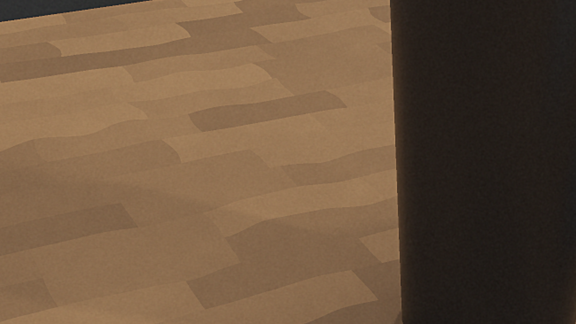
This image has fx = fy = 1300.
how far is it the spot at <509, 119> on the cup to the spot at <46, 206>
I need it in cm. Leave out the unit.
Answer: 17.4
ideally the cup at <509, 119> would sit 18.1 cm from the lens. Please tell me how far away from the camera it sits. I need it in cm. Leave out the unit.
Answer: 30.1
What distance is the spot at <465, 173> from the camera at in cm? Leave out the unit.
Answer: 31.3
